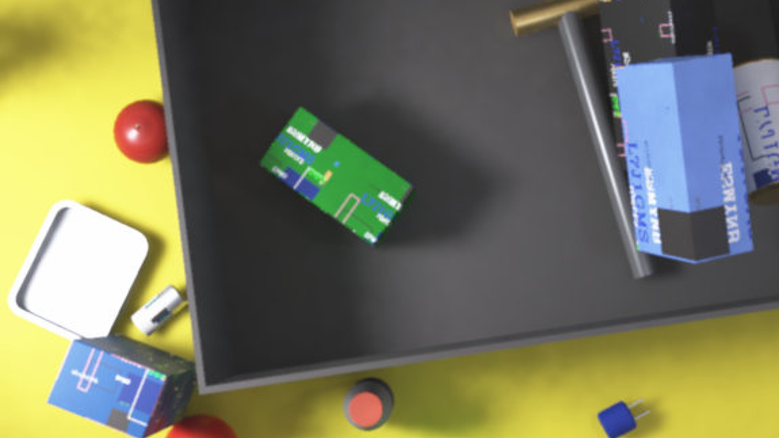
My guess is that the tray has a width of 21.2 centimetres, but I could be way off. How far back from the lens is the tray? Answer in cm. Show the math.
Actual size ≈ 10.9 cm
Edges: (32, 250), (131, 298)
Size in pixels = √((131 - 32)² + (298 - 250)²) = 110 px
Focal length ≈ 1210 px
Depth = focal length × actual size / size in pixels = 1210 × 10.9 / 110 = 119.9 cm
